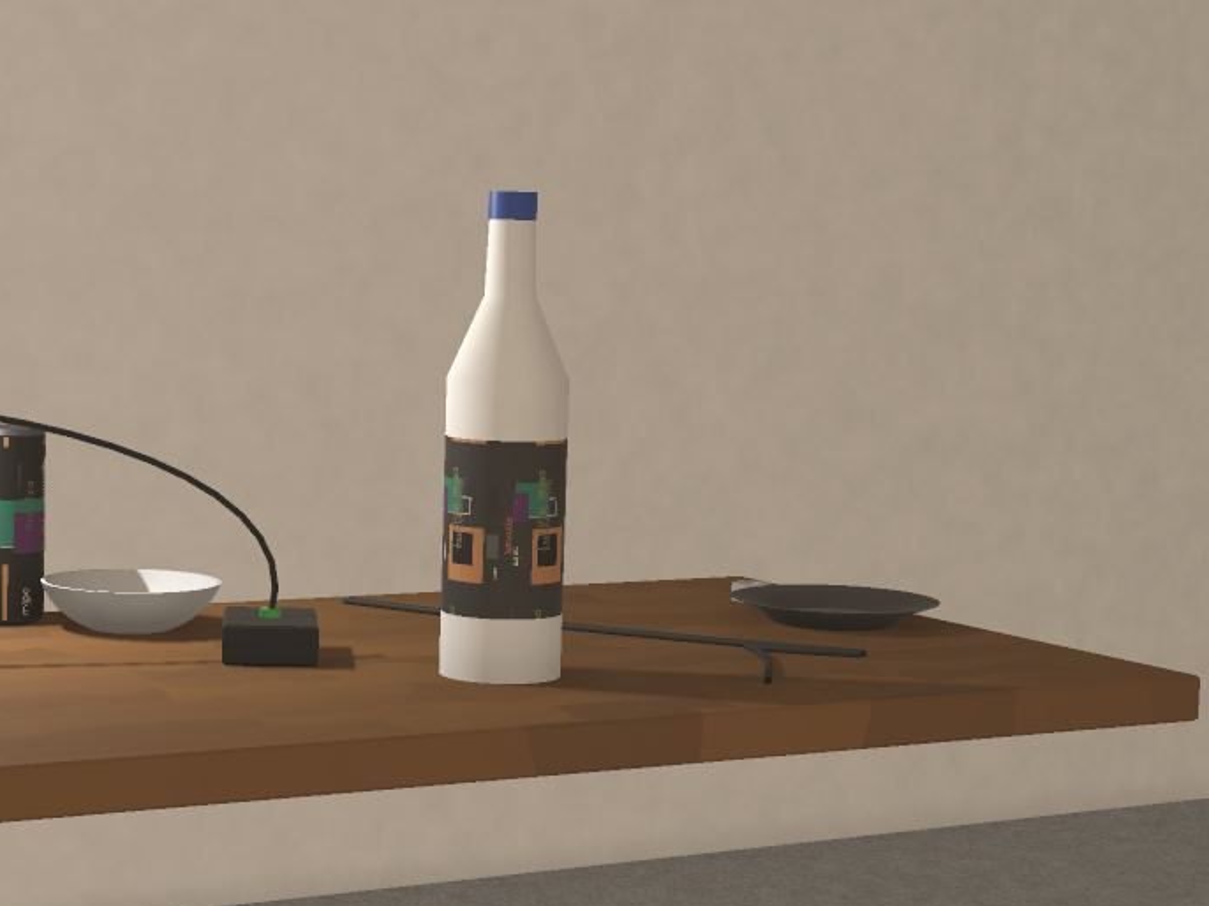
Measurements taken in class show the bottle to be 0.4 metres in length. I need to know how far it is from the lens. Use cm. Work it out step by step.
True size = 40.0 cm (from the question)
Edge pixels: (499, 683), (513, 193)
Apparent size = √((513 − 499)² + (683 − 193)²) = 490 px
Focal length ≈ 3080 px
Depth = focal length × true size ÷ apparent size = 3080 × 40.0 ÷ 490 = 251.4 cm
